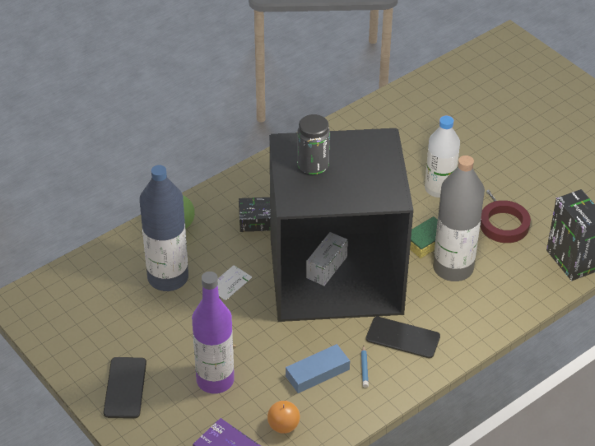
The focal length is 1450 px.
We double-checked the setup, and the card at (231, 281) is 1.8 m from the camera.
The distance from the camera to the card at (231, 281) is 1.8 m.
